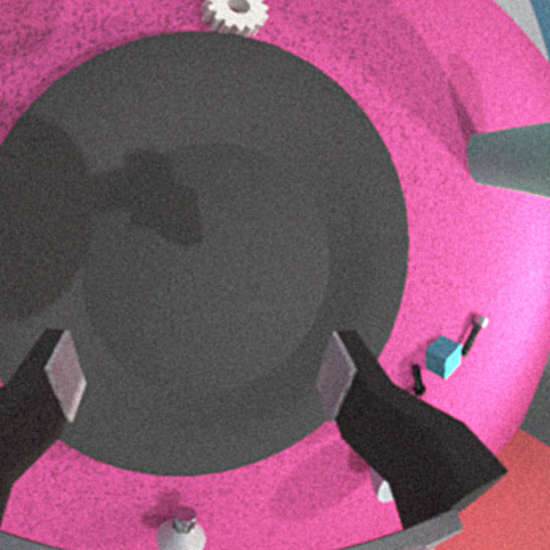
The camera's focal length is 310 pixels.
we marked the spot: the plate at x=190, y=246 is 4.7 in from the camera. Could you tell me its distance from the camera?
4.7 in
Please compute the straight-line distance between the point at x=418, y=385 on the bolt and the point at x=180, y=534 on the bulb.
about 7.6 in
